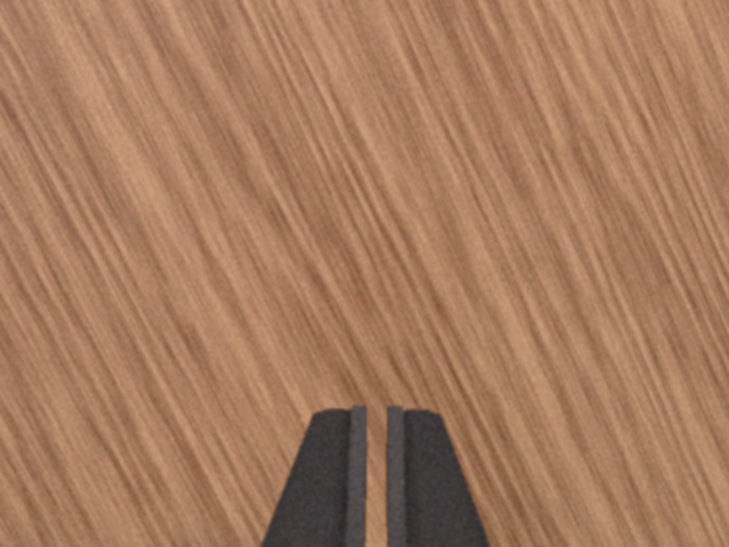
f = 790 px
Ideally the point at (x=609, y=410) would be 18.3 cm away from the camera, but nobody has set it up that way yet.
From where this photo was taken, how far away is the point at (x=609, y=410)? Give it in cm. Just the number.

24.3

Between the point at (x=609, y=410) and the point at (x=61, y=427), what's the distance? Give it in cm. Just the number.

16.4

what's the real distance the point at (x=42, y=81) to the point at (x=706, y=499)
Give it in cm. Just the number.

23.5

